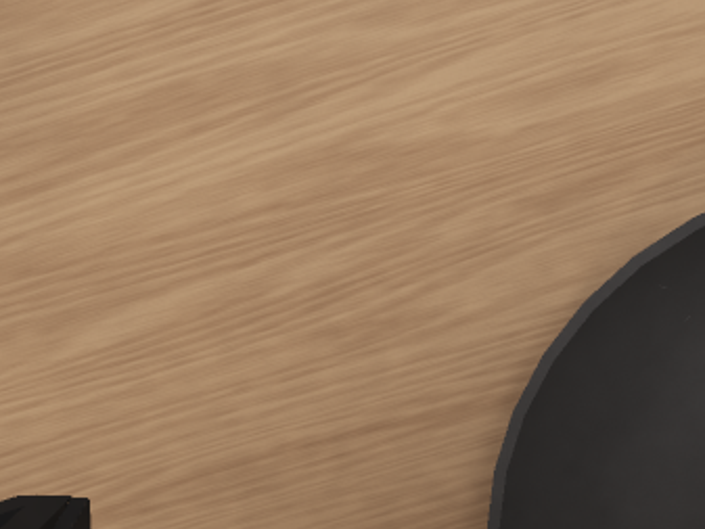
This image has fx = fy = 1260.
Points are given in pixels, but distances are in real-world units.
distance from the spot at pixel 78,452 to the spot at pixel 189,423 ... 3 cm.
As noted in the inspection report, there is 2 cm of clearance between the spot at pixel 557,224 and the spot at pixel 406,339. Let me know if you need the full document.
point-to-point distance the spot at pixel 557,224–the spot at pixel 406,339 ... 2 cm.
